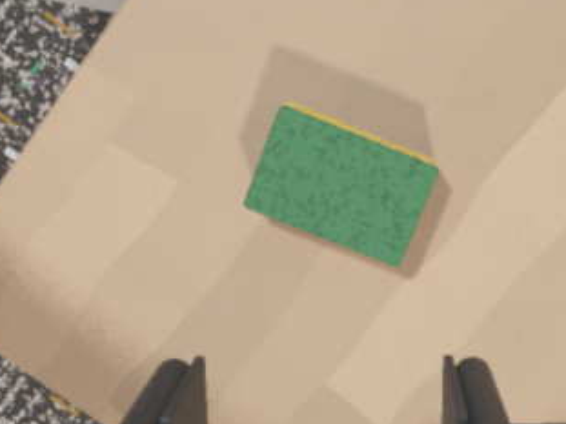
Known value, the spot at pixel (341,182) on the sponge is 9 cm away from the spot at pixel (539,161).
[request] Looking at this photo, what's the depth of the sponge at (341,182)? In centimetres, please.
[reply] 30.9
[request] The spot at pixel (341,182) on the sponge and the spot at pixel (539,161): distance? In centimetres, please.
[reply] 9
